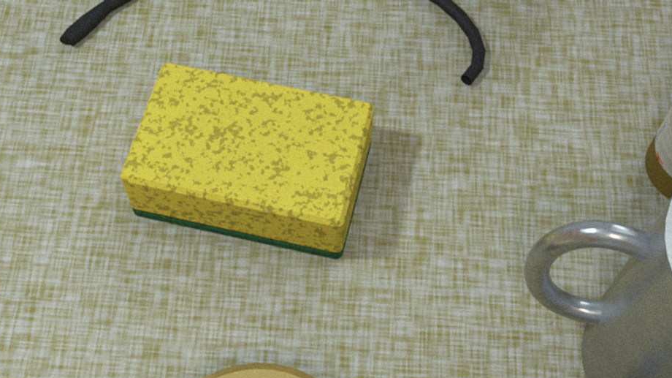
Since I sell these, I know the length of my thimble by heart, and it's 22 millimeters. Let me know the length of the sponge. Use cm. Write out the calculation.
Distance: about 41.0 cm
Endpoints: (136, 133), (360, 182)
Apparent size = sqrt((360 - 136)^2 + (182 - 133)^2) = 229 px
Focal length: about 930 px
Actual size = distance * apparent size / focal length = 41.0 * 229 / 930 = 10.1 cm
